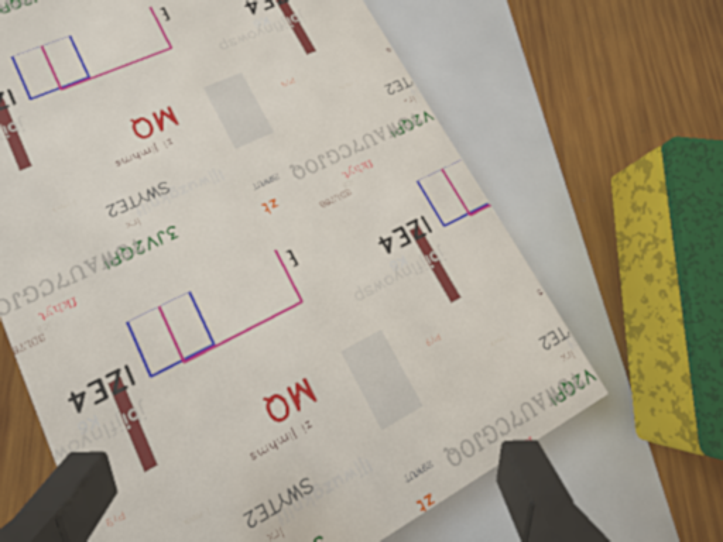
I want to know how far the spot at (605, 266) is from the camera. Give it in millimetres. 176
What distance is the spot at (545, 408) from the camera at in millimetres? 138
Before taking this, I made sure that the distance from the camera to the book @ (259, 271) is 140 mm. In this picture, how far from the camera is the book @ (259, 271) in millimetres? 140
